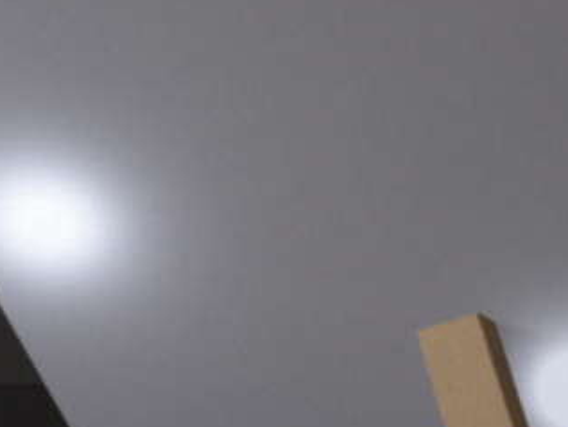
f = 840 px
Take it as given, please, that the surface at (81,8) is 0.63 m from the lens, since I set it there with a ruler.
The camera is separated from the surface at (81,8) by 0.63 m.
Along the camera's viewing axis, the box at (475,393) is 0.406 m out.
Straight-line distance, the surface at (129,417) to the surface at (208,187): 0.16 m.
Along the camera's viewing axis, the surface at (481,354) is 0.409 m out.
